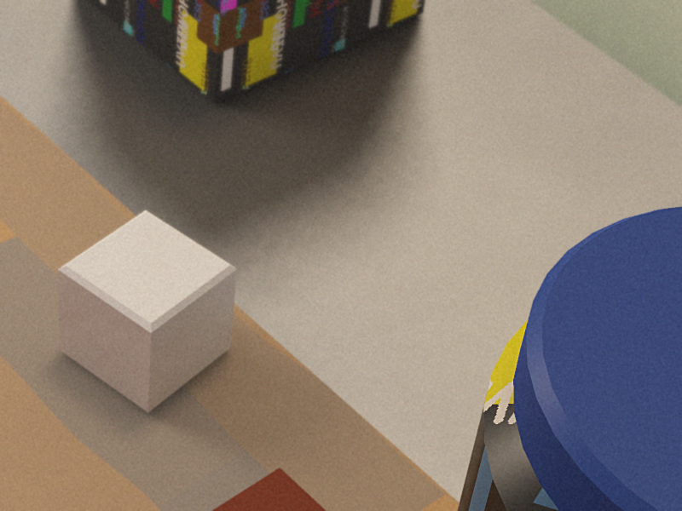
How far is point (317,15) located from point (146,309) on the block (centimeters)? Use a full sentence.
The direct distance between point (146,309) on the block and point (317,15) works out to 16.1 centimeters.
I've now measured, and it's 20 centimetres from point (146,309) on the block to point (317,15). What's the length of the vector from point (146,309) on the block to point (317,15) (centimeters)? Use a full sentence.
Between point (146,309) on the block and point (317,15), the distance is 20 centimeters.
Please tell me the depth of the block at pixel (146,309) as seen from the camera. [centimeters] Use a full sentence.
The block at pixel (146,309) has a depth from the camera of 48 centimeters.
